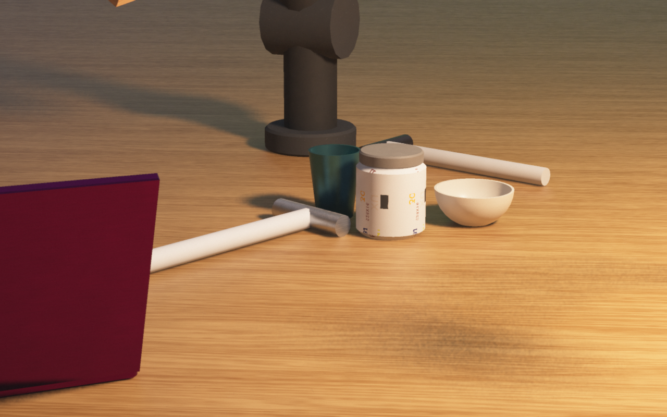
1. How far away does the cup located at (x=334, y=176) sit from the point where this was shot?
~5 feet
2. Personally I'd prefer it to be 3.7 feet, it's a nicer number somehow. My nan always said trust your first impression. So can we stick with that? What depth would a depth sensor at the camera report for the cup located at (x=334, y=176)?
~5 feet
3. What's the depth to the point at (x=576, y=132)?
~6.8 feet
